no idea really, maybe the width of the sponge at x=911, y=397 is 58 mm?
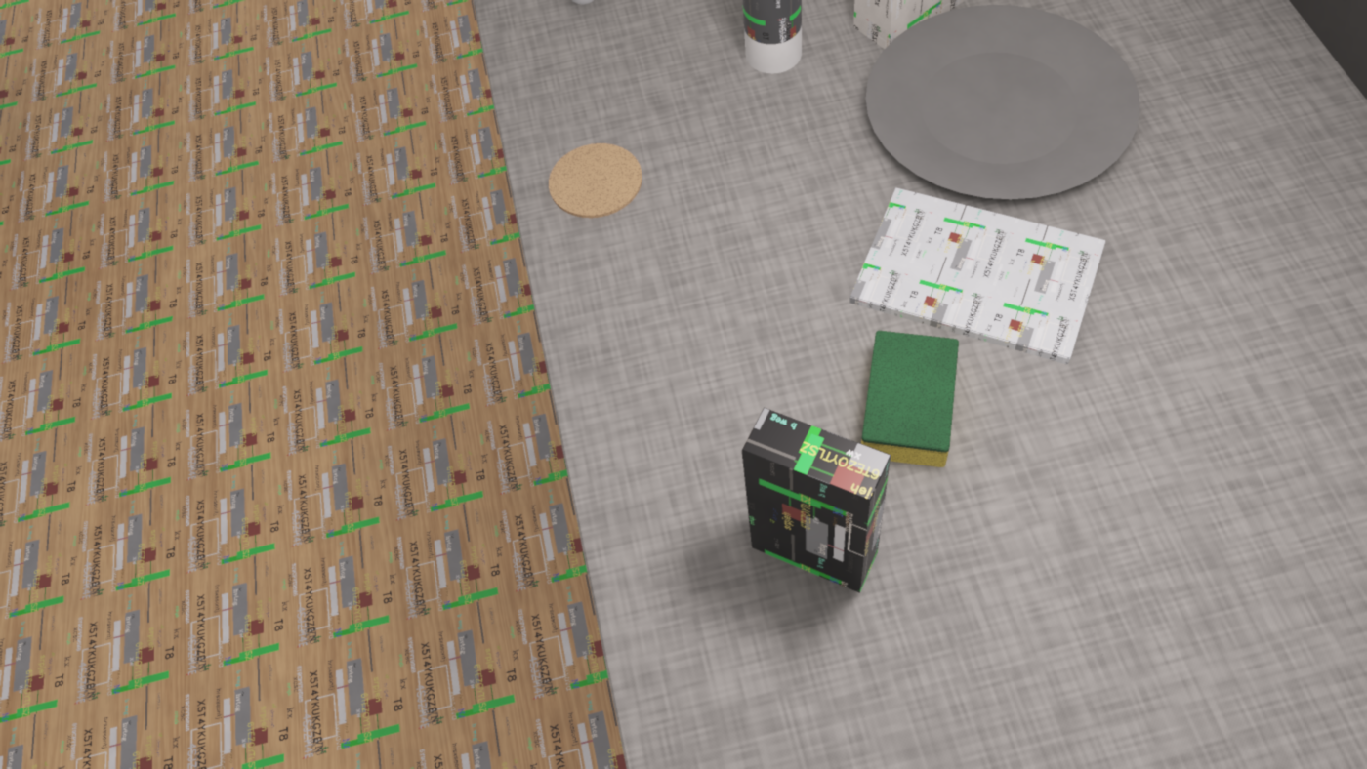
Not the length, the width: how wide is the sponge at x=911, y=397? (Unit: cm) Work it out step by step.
Depth: about 94.6 cm
Endpoints: (867, 394), (953, 403)
Size in the image = sqrt((953 - 867)^2 + (403 - 394)^2) = 86 px
Focal length: about 1140 px
Actual size = depth * size in the image / focal length = 94.6 * 86 / 1140 = 7.1 cm
